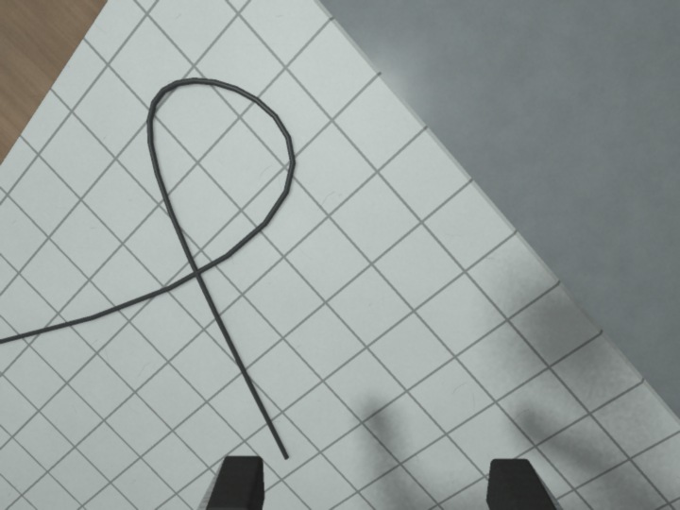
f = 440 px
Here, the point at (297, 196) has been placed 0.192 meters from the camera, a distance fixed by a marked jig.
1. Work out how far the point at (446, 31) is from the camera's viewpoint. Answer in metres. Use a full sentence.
The camera is separated from the point at (446, 31) by 0.793 meters.
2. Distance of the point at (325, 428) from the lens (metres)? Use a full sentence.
The z-distance from the camera to the point at (325, 428) is 0.218 meters.
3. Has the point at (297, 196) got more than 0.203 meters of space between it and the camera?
no
